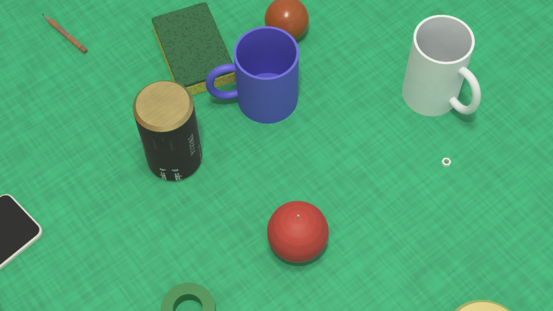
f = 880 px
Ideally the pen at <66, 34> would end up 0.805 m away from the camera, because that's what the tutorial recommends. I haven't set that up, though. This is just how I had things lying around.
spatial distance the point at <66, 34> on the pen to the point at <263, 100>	0.292 m.
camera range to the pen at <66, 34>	1.138 m.
